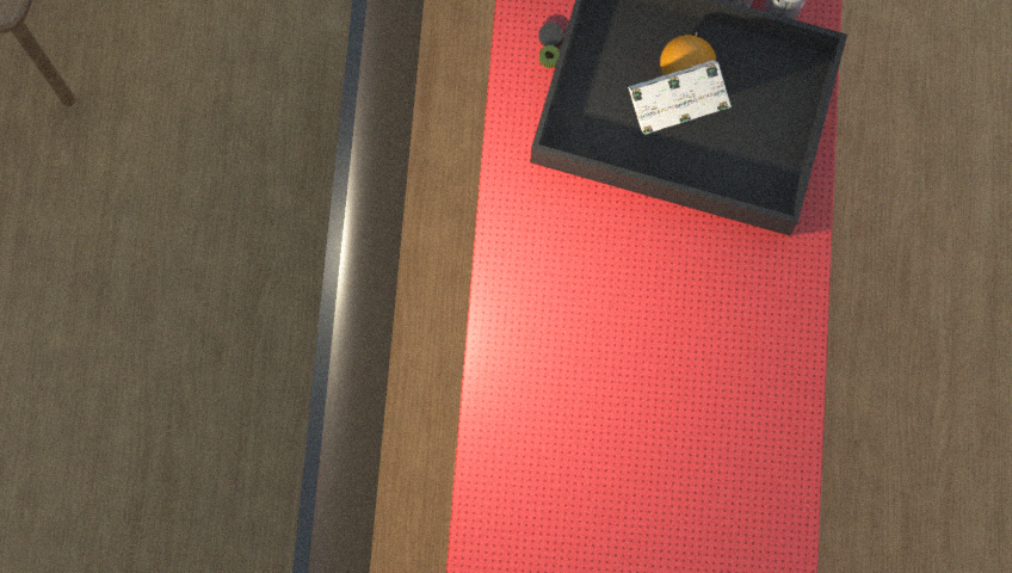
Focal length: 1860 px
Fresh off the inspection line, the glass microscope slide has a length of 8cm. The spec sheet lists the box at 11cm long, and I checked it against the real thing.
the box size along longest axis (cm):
11
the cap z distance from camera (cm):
233
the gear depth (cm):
233
